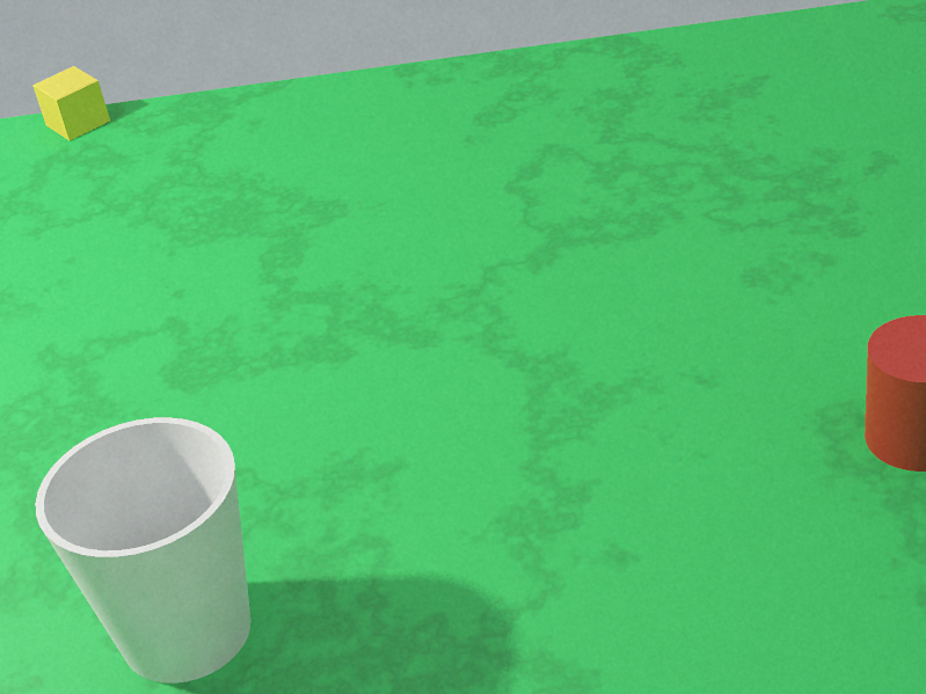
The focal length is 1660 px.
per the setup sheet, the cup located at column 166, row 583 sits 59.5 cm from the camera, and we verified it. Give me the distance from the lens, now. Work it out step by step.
Depth = 59.5 cm, as given
There's nothing to calculate: the depth is 59.5 cm.
